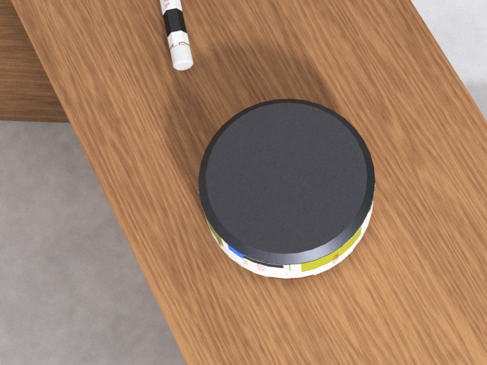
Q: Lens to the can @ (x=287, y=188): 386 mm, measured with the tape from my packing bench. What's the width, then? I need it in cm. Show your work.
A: Depth ≈ 38.6 cm (your figure)
Endpoints: (198, 189), (374, 189)
Span in pixels = 374 - 198 = 176 px
Focal length ≈ 1070 px
Physical span = depth × span in pixels / focal length = 38.6 × 176 / 1070 = 6.3 cm
